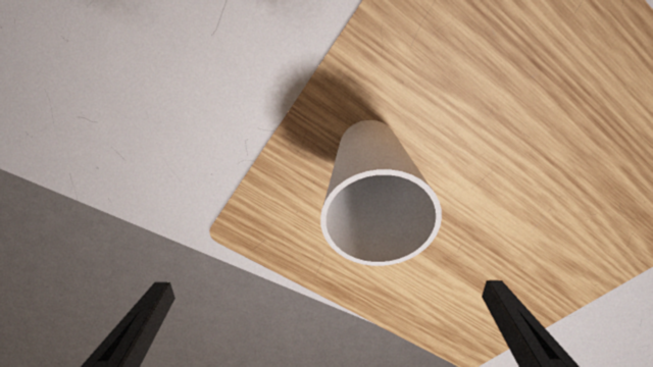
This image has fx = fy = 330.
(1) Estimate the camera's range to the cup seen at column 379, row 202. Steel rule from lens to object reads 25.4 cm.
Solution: 25.4 cm
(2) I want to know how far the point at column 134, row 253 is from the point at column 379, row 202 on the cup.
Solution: around 159.3 cm
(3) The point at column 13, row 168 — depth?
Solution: around 30.9 cm
